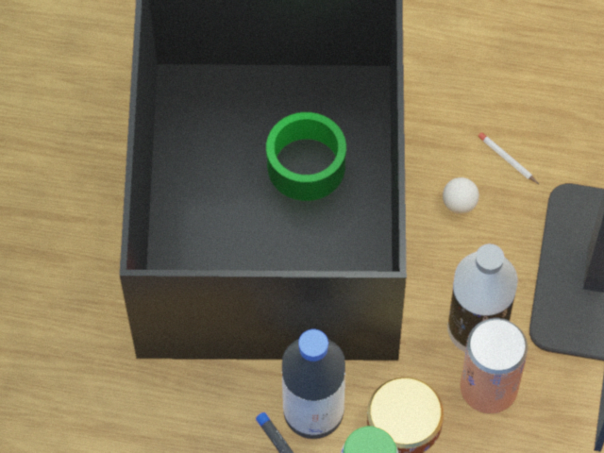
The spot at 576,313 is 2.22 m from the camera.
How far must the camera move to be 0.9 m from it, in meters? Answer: 1.32
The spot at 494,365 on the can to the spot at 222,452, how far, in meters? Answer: 0.32
